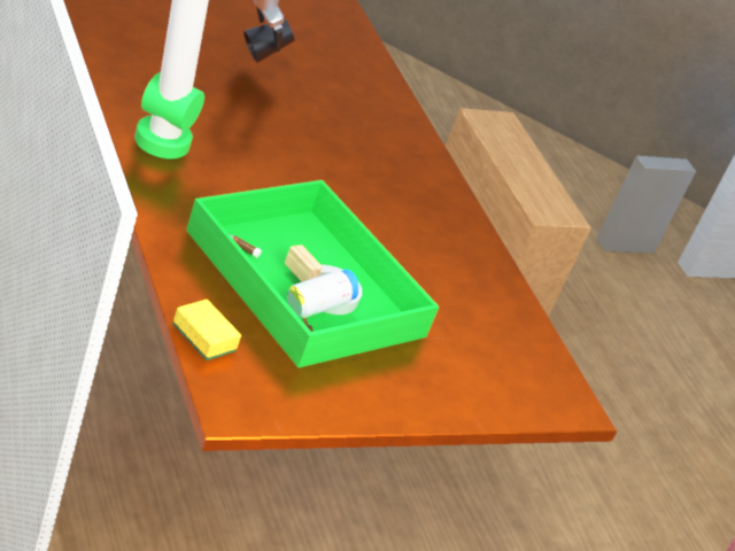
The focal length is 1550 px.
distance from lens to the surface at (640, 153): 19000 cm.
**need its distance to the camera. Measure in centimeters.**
That 19000 cm doesn't fit this picture. I'd estimate 546 cm.

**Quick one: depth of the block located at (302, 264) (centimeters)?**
approximately 289 cm

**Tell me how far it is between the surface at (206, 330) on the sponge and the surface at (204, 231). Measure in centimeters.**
approximately 29 cm

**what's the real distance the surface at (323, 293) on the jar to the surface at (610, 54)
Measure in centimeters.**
approximately 281 cm

